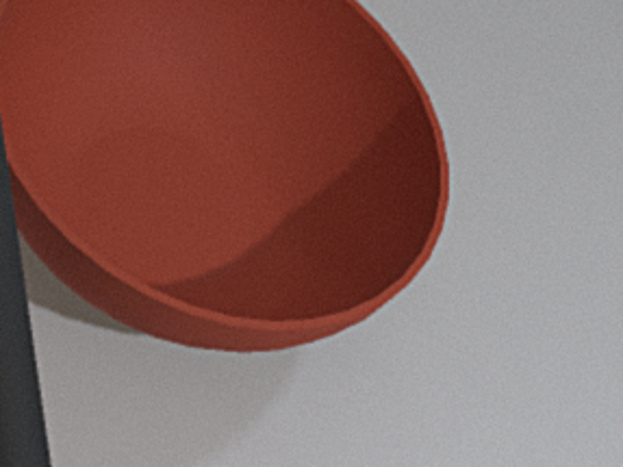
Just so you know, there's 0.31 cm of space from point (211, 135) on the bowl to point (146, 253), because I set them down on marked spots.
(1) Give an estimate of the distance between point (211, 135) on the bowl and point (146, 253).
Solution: That 0.31 cm doesn't fit this picture. I'd estimate 5.6 cm.
